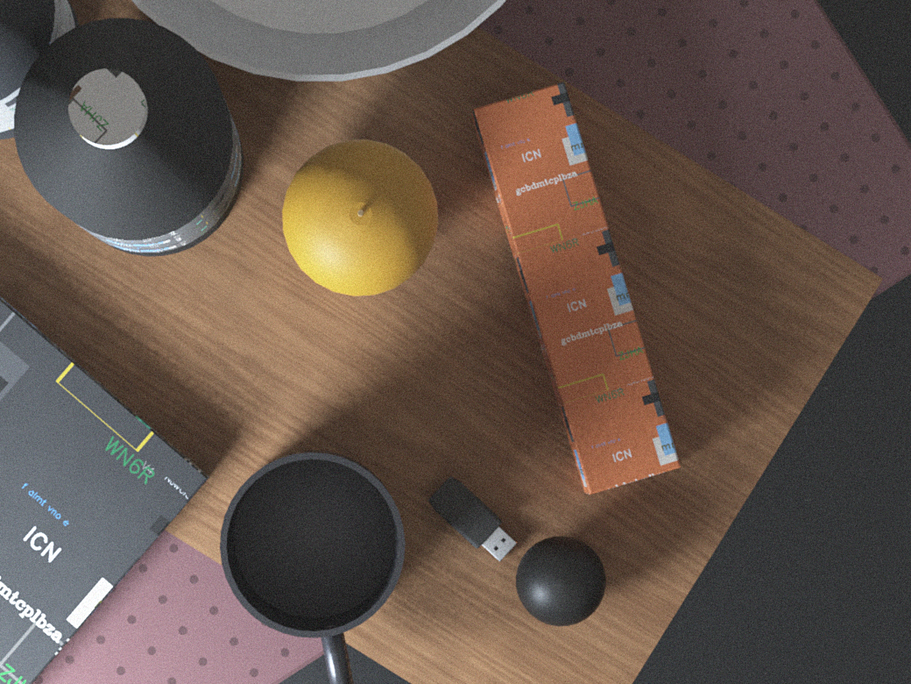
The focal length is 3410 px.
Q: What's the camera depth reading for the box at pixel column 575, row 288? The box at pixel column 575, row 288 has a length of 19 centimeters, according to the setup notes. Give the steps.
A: Real span ≈ 19.0 cm (your figure)
Opposite edges: (517, 96), (633, 481)
Apparent span = sqrt((633 - 517)^2 + (481 - 96)^2) = 402 px
Distance = focal length * real span / apparent span = 3410 * 19.0 / 402 = 161.2 cm
